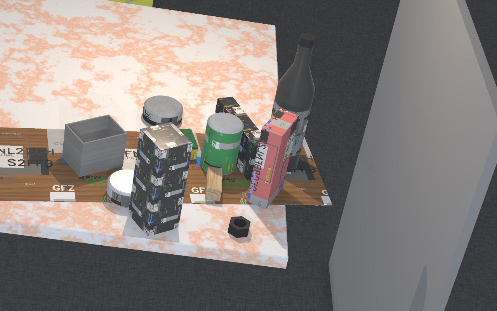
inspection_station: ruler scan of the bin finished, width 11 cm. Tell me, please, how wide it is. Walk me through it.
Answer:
Real size = 11.0 cm, as given
Answer: 11.0 cm
